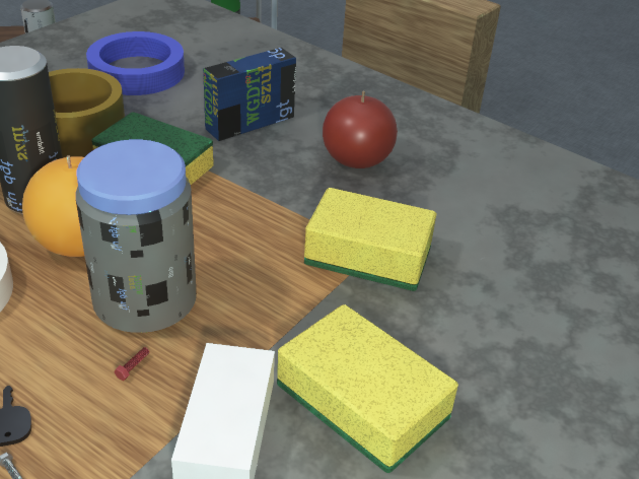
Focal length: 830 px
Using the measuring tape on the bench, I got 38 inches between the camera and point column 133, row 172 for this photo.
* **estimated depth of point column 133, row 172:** 38 inches
